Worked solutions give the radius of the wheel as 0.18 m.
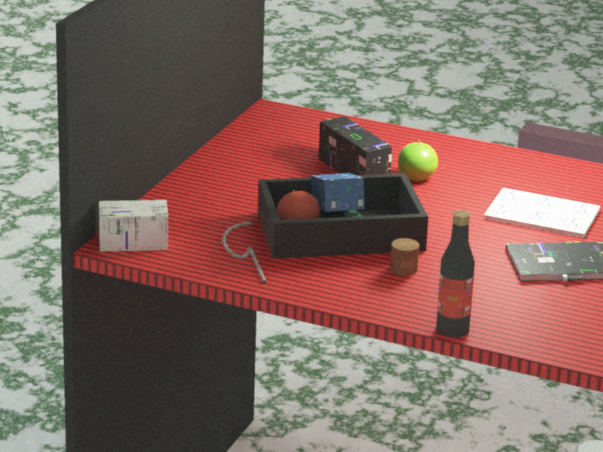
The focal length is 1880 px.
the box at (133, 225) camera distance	3.58 m
